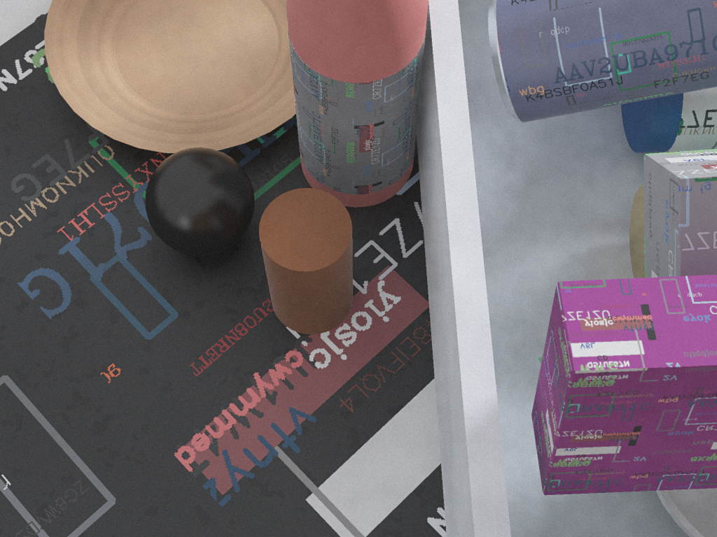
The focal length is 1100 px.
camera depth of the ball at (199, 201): 54.7 cm
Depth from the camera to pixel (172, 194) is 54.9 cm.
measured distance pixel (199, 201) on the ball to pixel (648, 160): 21.7 cm
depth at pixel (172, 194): 54.9 cm
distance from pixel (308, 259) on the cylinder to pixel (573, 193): 17.9 cm
